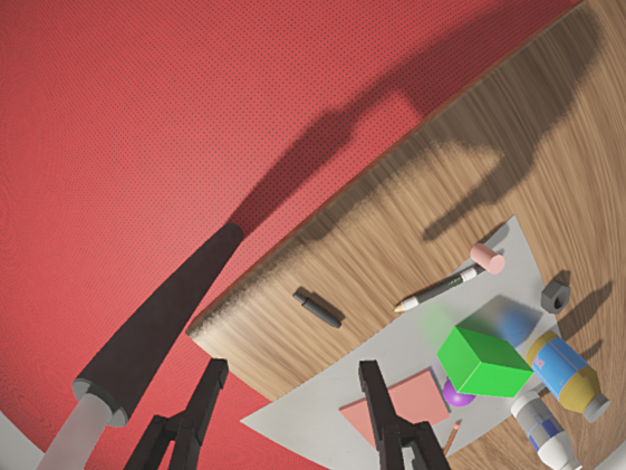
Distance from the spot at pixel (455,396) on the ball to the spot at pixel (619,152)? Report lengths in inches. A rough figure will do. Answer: 13 inches
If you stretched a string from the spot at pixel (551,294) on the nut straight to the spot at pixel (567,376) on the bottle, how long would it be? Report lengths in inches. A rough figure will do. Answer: 4 inches
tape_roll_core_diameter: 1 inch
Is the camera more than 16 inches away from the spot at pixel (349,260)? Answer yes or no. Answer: no
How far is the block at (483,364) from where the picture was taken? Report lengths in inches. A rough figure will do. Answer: 7 inches
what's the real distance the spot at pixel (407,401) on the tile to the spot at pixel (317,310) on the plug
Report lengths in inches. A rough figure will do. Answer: 6 inches
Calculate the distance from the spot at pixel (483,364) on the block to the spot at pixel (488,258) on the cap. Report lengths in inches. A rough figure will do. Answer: 3 inches
